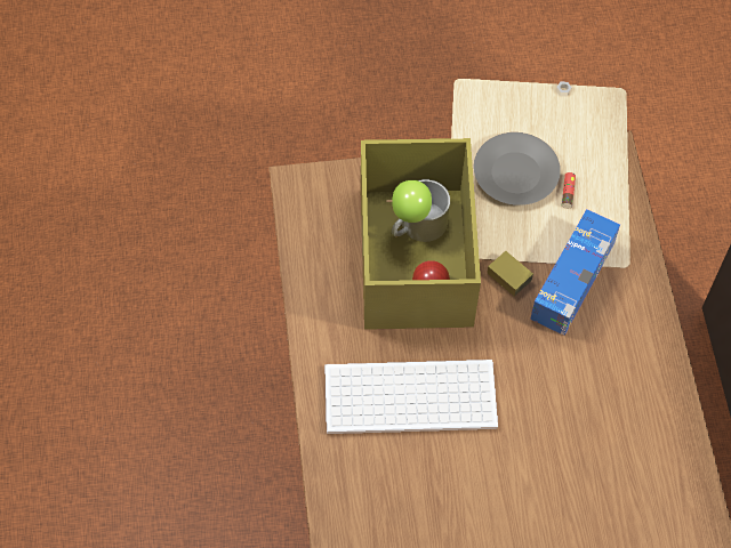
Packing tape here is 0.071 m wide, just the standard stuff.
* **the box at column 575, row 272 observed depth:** 2.63 m
